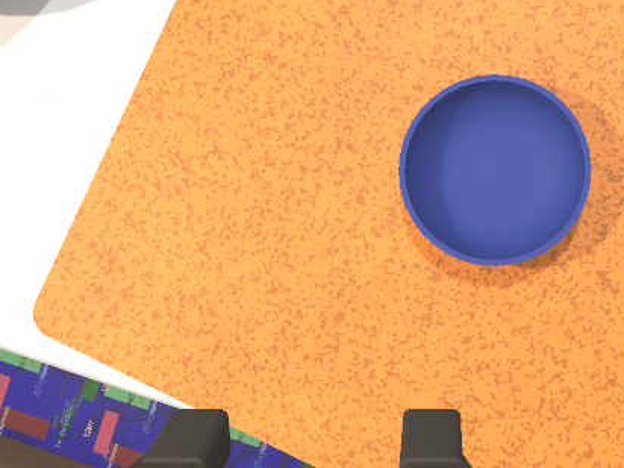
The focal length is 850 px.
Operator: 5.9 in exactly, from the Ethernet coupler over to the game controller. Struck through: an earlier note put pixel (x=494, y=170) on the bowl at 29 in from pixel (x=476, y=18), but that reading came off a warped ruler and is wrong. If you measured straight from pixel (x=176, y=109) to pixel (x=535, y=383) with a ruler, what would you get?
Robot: 9.2 in
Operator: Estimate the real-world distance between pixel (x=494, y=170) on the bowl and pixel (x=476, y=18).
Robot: 3.1 in
